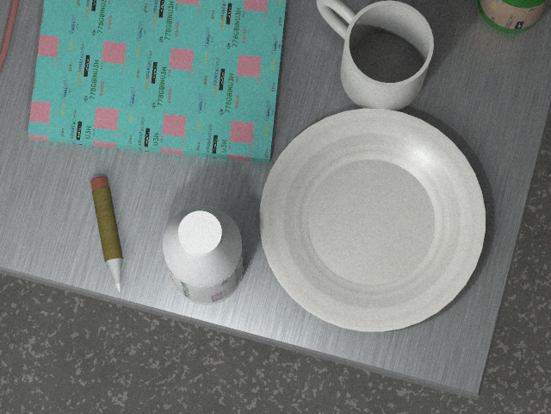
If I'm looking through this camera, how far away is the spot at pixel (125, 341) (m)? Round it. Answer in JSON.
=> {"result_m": 2.3}
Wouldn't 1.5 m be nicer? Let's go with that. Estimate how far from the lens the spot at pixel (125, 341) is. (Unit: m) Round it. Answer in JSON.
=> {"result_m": 2.3}
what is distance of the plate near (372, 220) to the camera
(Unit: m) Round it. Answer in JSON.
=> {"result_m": 1.6}
